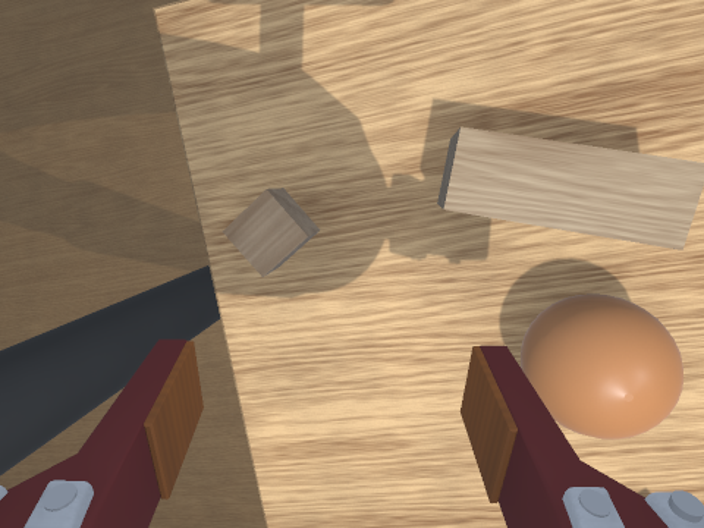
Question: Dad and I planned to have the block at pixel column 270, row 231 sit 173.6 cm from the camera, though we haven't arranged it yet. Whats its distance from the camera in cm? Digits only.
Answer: 19.2

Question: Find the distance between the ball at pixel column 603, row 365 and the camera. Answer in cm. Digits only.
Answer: 15.5

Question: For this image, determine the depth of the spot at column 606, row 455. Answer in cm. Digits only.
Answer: 21.6

